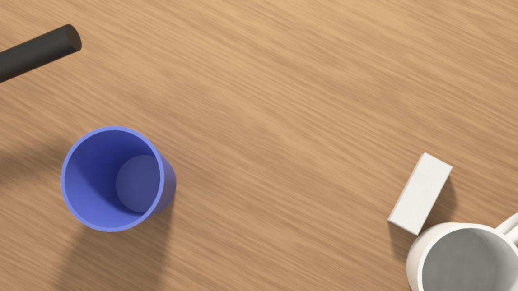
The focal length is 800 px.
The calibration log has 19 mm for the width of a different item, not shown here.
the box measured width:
27 mm.
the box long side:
63 mm.
